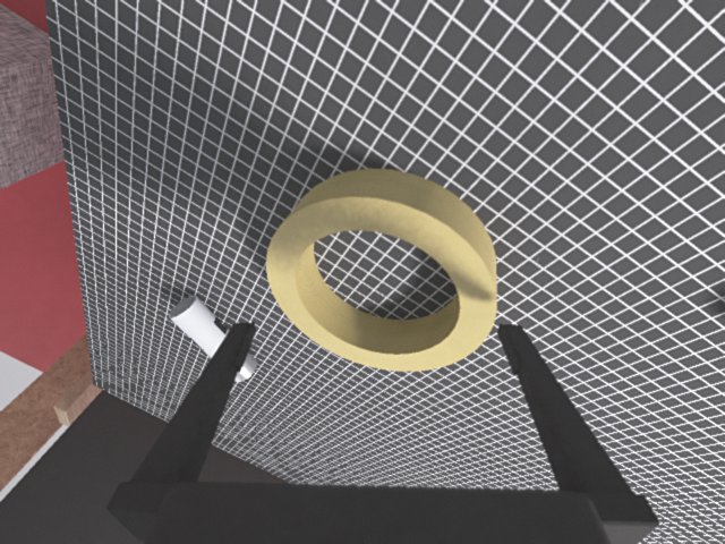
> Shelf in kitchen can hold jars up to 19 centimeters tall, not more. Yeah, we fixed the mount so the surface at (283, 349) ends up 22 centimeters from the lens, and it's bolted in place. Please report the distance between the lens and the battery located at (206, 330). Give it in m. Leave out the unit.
0.203
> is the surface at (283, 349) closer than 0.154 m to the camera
No
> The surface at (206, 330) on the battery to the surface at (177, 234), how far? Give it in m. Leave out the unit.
0.06
